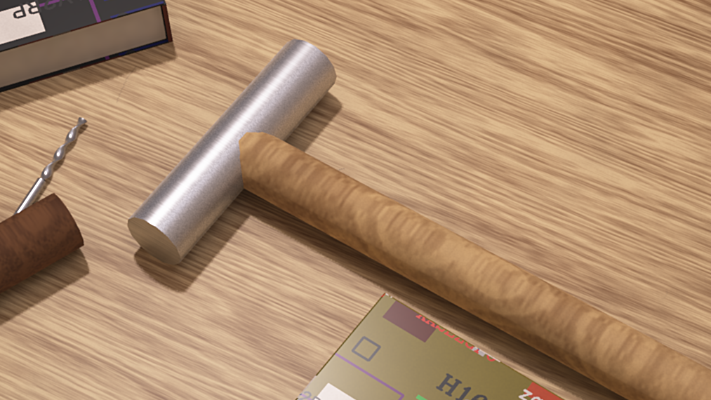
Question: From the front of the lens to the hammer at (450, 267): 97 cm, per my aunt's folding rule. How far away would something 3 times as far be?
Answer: 291 cm

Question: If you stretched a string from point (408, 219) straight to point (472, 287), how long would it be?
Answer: about 5 cm

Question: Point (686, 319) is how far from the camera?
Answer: about 98 cm

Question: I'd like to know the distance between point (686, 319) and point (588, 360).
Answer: about 8 cm

